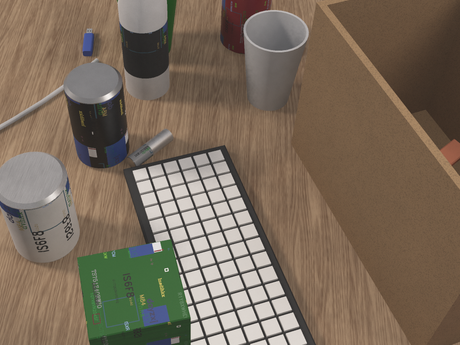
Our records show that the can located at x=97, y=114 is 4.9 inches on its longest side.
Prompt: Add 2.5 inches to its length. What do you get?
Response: 7.4 inches.

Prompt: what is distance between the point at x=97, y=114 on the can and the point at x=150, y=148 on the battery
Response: 3.8 inches.

